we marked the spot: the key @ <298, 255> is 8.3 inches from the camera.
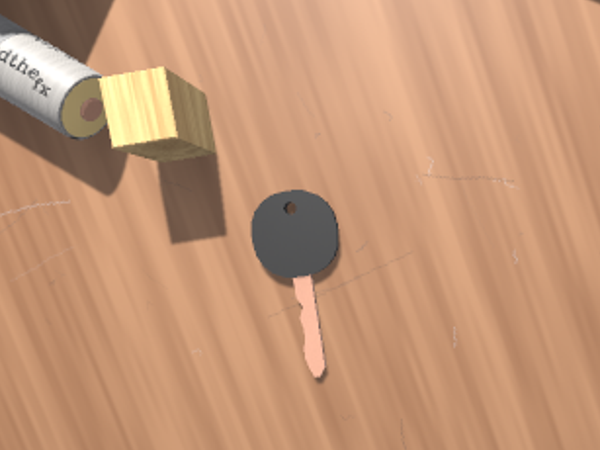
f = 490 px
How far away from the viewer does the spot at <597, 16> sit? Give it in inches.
7.3 inches
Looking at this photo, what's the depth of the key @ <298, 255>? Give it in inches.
8.3 inches
